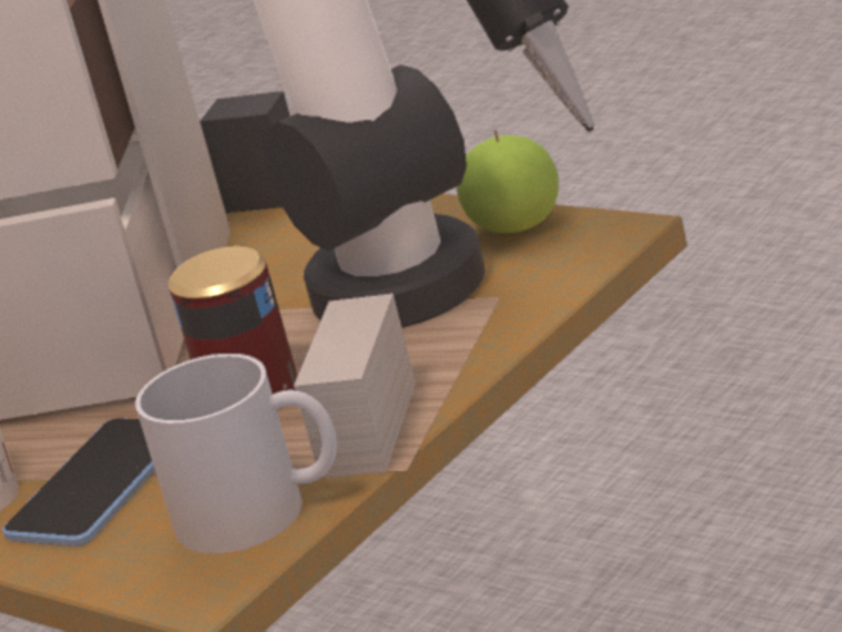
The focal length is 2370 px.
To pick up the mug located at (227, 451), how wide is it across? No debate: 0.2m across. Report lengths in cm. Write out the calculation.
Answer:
Real size = 20.0 cm (given)
There's nothing to calculate: the width is 20.0 cm.
